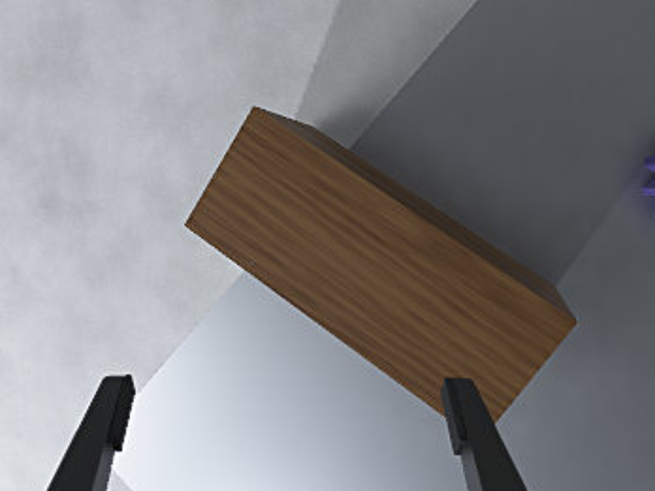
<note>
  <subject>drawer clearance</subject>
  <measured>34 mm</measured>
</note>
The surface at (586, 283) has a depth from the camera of 278 mm.
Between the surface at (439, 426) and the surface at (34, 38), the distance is 289 mm.
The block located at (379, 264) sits 220 mm from the camera.
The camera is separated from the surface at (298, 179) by 225 mm.
